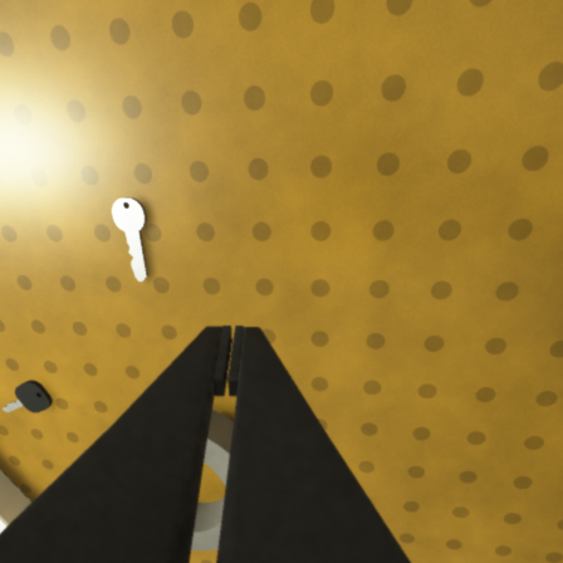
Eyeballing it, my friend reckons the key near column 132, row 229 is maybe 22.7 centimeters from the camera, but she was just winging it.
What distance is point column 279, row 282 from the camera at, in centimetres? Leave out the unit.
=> 20.4
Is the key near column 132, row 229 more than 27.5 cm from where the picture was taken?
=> nope
